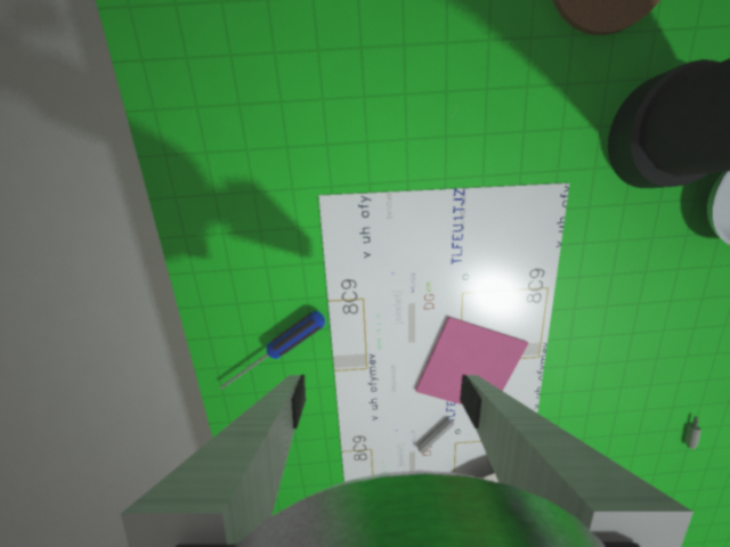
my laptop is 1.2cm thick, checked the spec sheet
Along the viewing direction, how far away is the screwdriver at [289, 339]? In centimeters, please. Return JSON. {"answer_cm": 23.1}
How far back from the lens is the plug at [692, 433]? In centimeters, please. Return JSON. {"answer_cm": 29.2}
